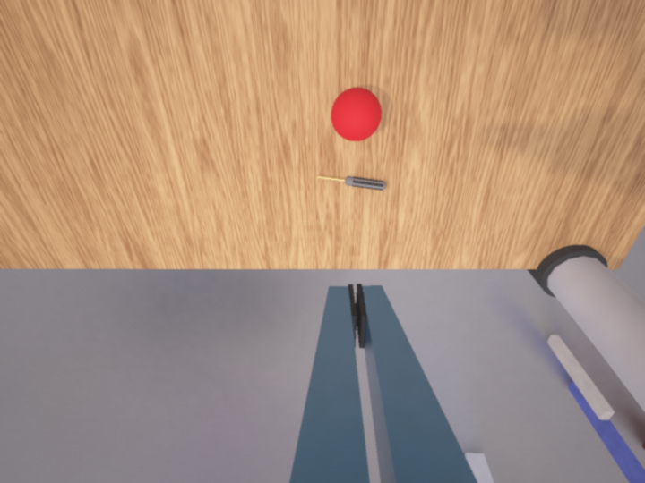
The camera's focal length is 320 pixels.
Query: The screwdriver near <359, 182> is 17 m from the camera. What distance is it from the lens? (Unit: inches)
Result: It looks closer to 17 in, so I'd double-check that 17 m.
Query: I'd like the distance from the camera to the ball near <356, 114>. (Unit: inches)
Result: Somewhere near 13 in.
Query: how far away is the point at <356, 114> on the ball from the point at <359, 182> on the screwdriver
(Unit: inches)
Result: Straight line: 4 in.
